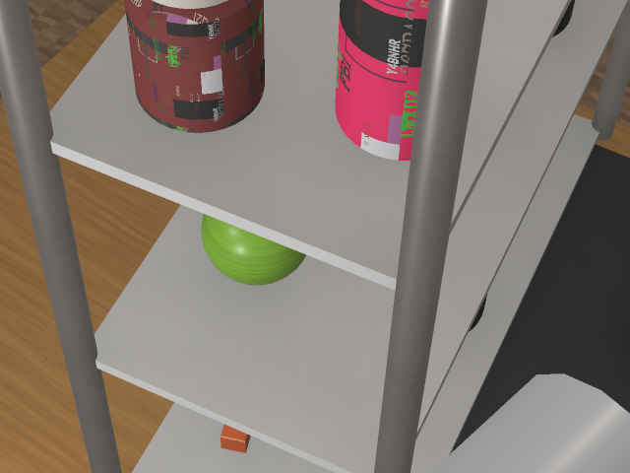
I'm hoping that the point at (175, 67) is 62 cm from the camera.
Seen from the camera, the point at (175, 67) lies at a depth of 66 cm.
